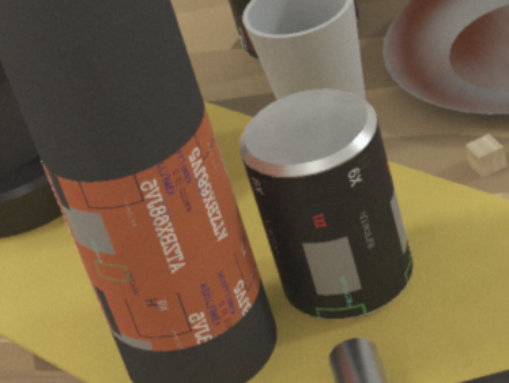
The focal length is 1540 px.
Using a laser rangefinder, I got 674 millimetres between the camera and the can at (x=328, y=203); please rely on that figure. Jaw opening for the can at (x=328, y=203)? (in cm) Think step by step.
Depth ≈ 67.4 cm (from the question)
Edges: (261, 221), (393, 188)
Apparent size = √((393 - 261)² + (221 - 188)²) = 136 px
True size = depth · apparent size / focal length = 67.4 · 136 / 1540 = 6.0 cm
